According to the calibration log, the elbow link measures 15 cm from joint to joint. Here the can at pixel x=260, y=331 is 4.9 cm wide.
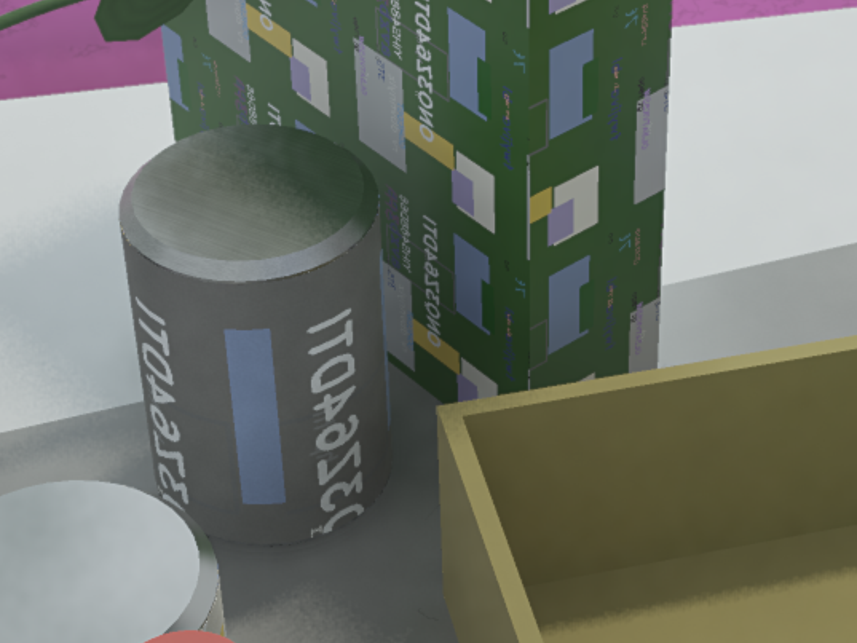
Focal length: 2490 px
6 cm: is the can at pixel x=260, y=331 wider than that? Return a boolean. false
